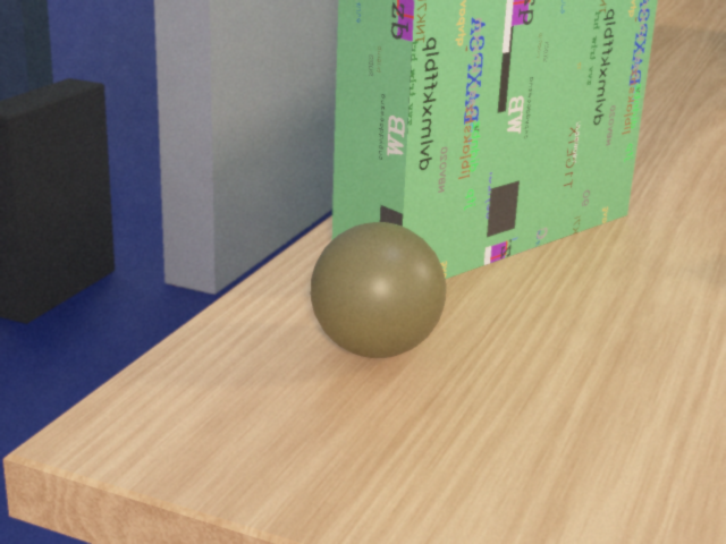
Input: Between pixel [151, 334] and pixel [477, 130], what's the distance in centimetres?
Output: 166.9 centimeters
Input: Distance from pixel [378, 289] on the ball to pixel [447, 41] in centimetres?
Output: 13.5 centimeters
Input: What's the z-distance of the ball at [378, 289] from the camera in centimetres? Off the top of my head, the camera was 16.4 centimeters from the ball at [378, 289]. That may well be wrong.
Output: 46.9 centimeters
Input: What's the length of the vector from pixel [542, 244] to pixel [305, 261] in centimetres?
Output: 13.7 centimeters
